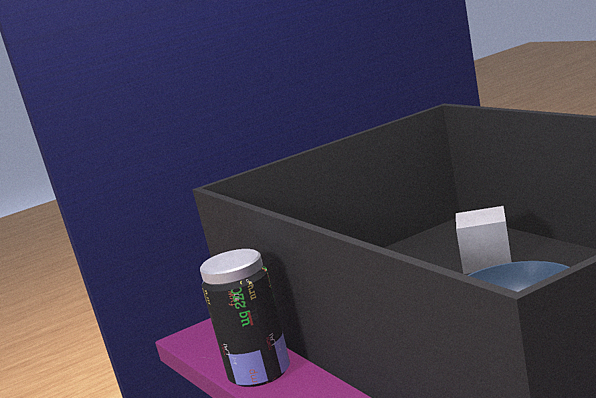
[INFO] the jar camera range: 37 inches
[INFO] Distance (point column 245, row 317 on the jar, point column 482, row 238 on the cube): 13 inches
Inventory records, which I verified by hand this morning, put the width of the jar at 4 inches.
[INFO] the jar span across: 4 inches
